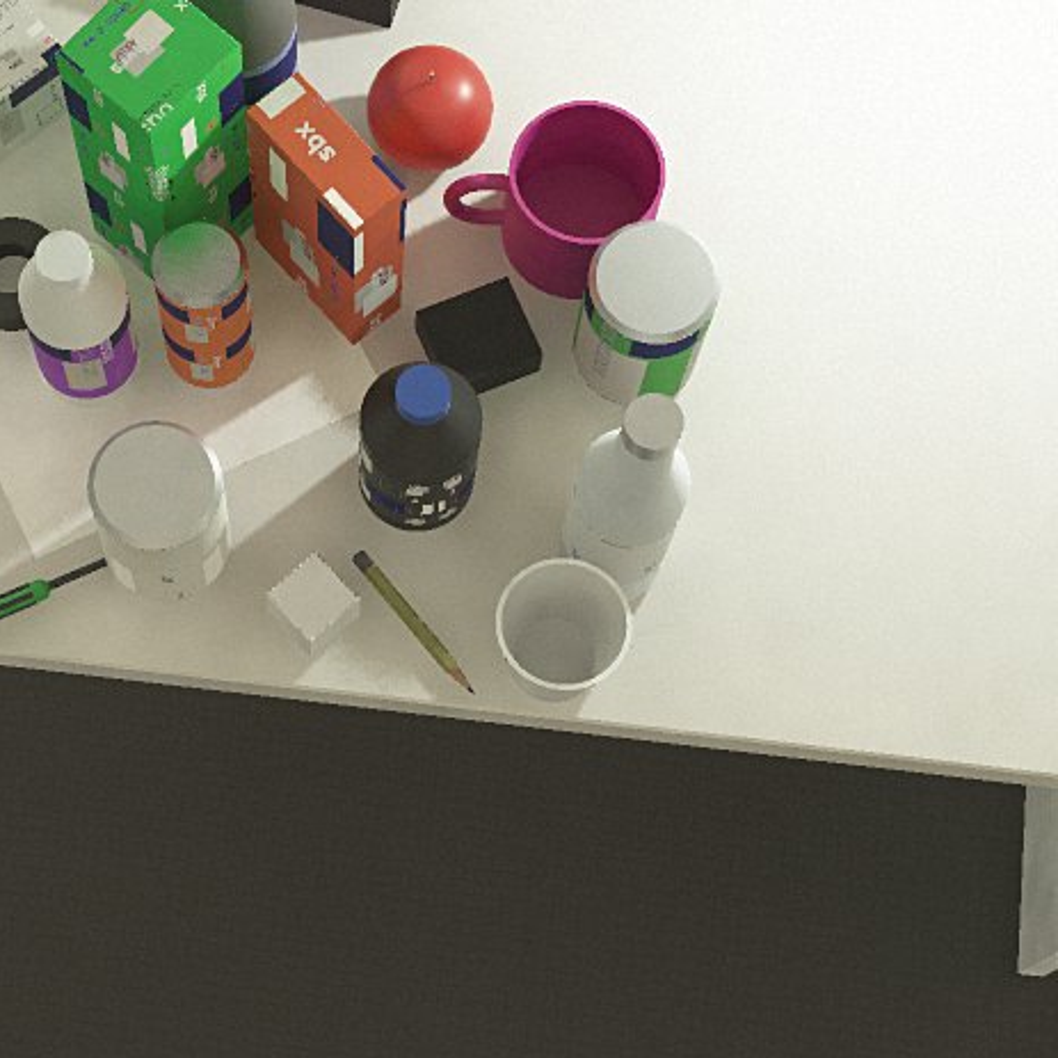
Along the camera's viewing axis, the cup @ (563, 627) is 1.5 metres out.
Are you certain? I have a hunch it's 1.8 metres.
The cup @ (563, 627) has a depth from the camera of 1.5 metres.
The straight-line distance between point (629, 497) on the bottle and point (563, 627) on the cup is 0.17 metres.
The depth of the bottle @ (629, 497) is 1.35 metres.
